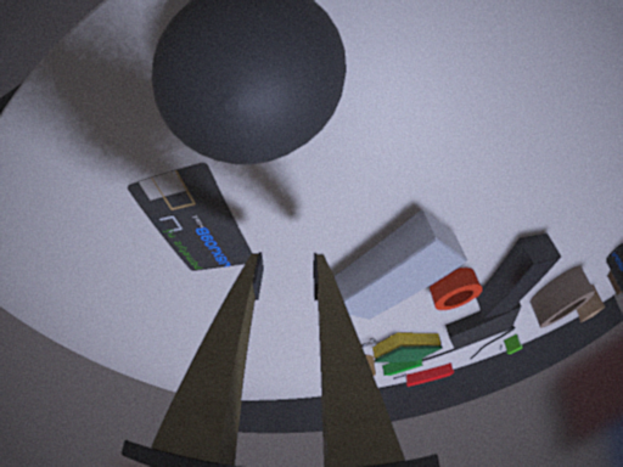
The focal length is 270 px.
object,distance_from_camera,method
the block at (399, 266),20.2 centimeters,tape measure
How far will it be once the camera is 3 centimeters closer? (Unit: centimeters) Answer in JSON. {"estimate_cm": 17.2}
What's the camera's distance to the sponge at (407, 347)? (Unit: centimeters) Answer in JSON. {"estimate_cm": 40}
